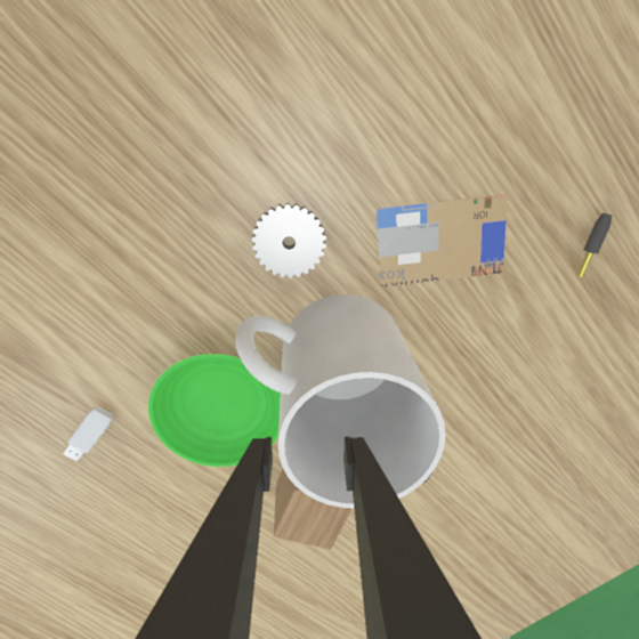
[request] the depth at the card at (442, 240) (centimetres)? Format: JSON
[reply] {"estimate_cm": 30.7}
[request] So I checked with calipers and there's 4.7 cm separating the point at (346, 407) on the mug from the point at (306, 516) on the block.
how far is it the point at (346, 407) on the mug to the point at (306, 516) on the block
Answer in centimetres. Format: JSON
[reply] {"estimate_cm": 4.7}
